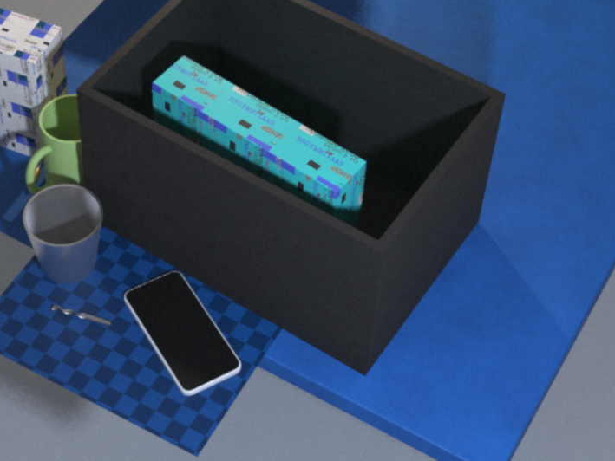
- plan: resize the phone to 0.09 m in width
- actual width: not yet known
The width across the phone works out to 0.07 m.
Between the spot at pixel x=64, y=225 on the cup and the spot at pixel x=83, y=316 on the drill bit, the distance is 0.12 m.
